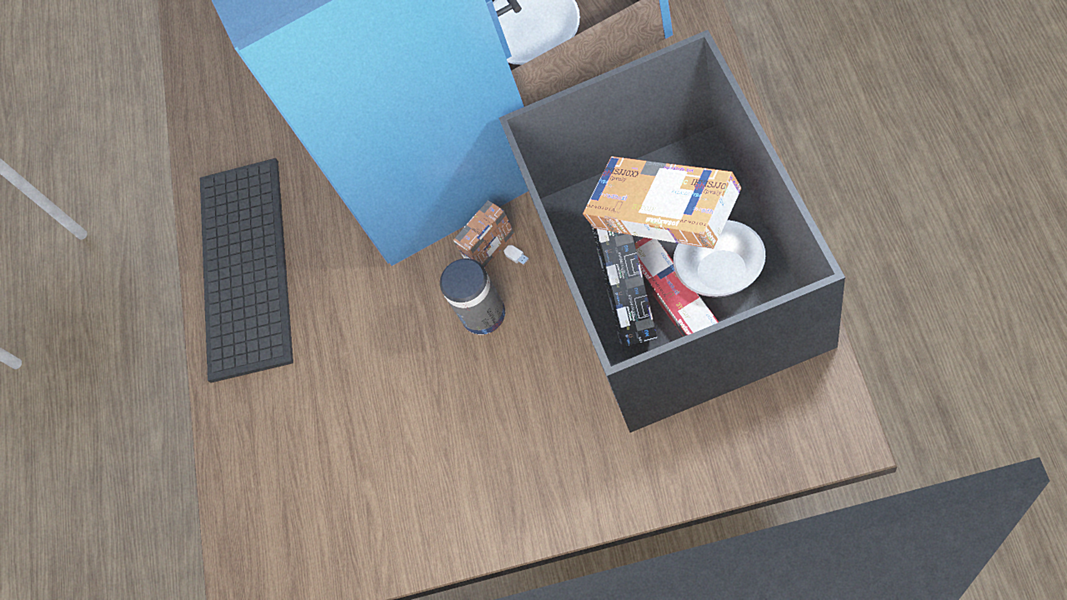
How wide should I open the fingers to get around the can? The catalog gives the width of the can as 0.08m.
0.08m
